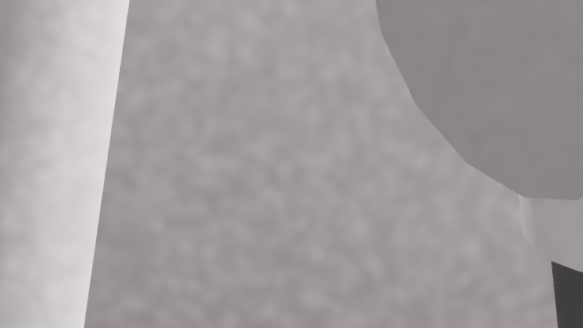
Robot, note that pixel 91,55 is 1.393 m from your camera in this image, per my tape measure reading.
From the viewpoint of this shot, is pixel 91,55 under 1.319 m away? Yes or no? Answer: No
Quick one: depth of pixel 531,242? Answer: It's 1.232 m away.
